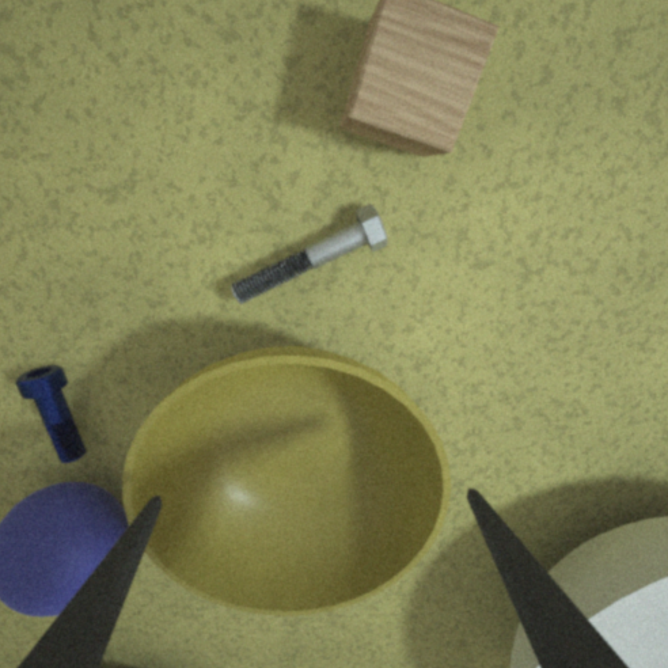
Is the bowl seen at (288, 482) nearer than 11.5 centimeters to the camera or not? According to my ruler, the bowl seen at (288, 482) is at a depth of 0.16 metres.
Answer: No
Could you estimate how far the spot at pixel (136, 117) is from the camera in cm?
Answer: 11.8
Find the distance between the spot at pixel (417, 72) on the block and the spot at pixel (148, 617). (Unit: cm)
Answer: 23.1
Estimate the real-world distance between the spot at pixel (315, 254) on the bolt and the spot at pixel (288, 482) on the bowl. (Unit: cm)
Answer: 8.9
